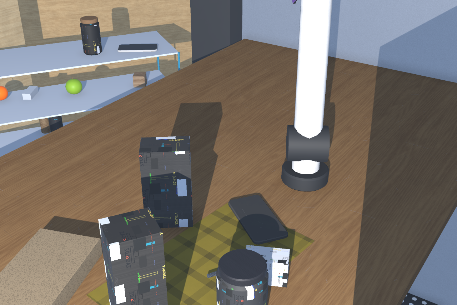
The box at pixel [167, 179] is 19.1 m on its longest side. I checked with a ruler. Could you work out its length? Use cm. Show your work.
19.1 m can't be right, so I'll go by the picture.
Depth ≈ 115.7 cm
Opposite edges: (164, 137), (167, 227)
Size in the image = √((167 − 164)² + (227 − 137)²) = 90 px
Focal length ≈ 570 px
Physical size = depth × size in the image ÷ focal length = 115.7 × 90 ÷ 570 = 18.3 cm
